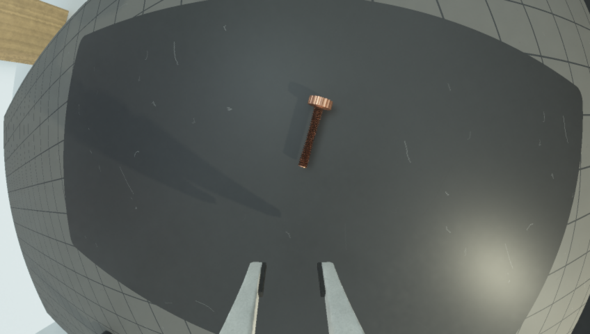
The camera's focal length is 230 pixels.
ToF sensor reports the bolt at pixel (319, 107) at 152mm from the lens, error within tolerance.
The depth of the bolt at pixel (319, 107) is 152mm.
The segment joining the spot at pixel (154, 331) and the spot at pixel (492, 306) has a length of 421mm.
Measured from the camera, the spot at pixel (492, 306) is 146mm away.
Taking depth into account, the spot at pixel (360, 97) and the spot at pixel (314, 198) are 81mm apart.
